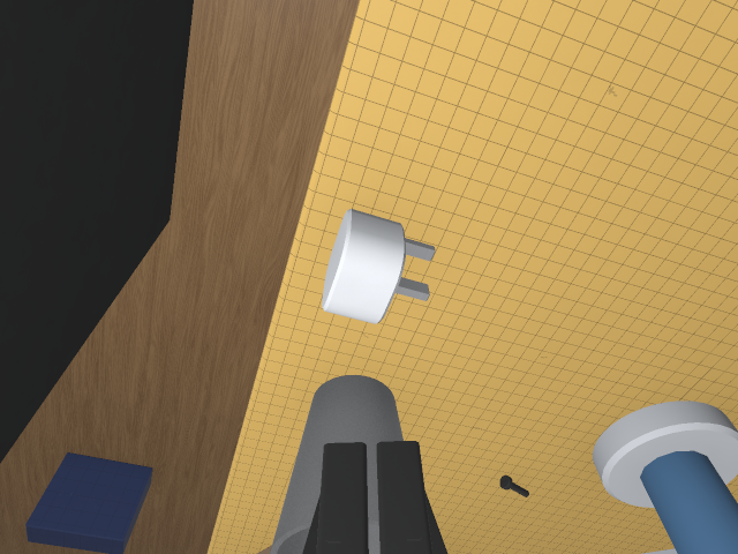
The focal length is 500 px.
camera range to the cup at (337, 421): 26.6 cm
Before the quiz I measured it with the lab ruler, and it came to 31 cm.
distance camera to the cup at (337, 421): 31 cm
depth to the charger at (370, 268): 23.8 cm
